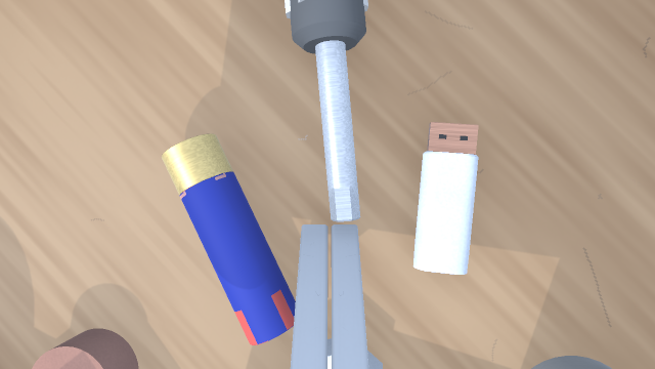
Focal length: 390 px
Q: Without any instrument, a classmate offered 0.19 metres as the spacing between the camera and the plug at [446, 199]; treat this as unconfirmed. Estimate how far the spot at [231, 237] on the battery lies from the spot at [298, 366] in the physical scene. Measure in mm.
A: About 45 mm, straight-line.
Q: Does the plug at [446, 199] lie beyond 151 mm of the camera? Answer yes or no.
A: no
